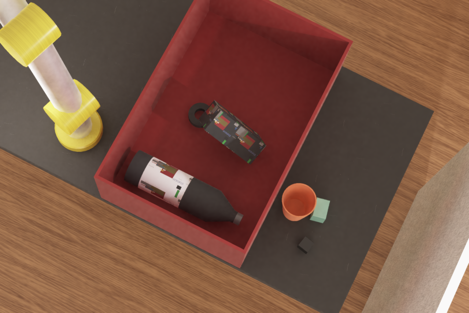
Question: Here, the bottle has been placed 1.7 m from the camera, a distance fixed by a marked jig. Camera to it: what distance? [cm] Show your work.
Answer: Distance from the camera ≈ 170.0 cm (given)
So the depth is 170.0 cm.
